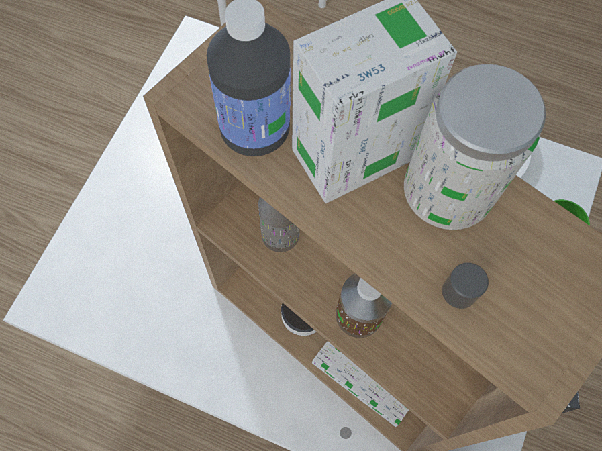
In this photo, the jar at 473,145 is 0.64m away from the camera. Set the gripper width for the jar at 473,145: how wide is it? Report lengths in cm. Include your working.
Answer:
Distance = 64.0 cm, as given
Opposite edges: (427, 114), (513, 176)
Span in pixels = sqrt((513 - 427)**2 + (176 - 114)**2) = 106 px
Focal length ~ 610 px
True span = distance * span in pixels / focal length = 64.0 * 106 / 610 = 11.1 cm
